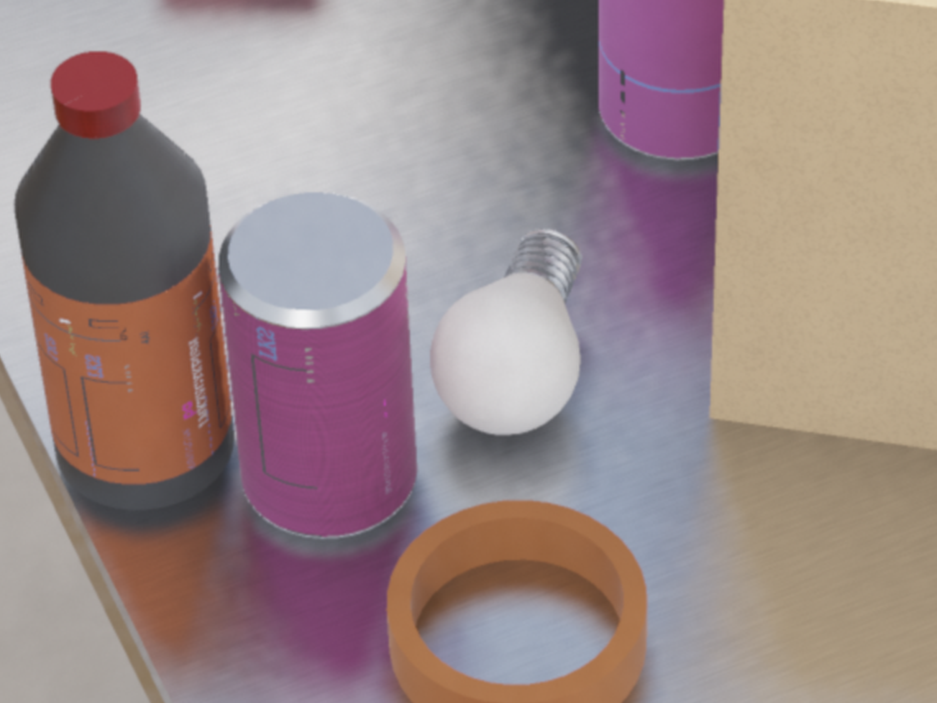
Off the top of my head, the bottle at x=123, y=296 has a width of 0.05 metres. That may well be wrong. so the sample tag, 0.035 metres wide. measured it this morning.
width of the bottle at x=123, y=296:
0.07 metres
